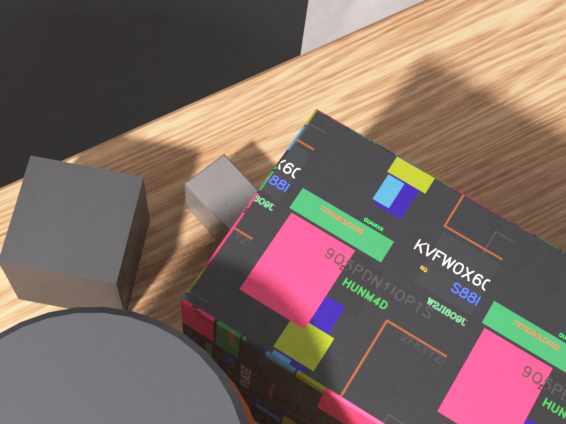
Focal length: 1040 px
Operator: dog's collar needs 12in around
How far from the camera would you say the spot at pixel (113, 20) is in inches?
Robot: Approx. 30.3in
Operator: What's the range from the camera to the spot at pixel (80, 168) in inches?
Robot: Approx. 13in
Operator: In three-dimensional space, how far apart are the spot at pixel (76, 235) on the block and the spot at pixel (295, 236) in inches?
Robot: Approx. 3.2in
